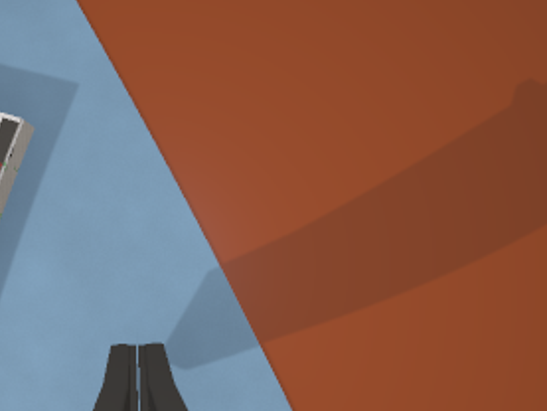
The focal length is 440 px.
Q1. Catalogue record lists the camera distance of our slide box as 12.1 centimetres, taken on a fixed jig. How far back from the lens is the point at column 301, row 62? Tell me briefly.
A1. Estimated at 17.7 centimetres.

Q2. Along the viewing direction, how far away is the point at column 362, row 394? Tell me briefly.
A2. Somewhere near 16.4 centimetres.

